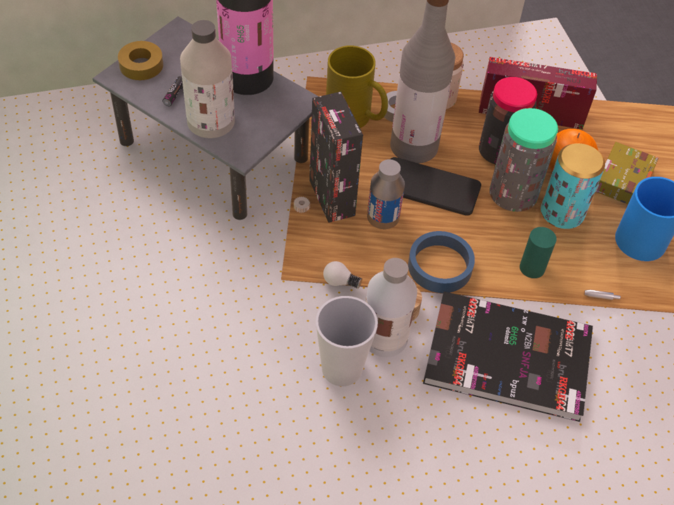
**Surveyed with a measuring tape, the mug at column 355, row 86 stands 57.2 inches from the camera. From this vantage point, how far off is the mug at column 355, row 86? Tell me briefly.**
It's 57.2 inches, as stated.

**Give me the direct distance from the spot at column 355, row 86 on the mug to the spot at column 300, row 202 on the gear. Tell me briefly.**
Straight line: 7.7 inches.

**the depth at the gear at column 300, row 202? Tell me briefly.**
The depth is 56.2 inches.

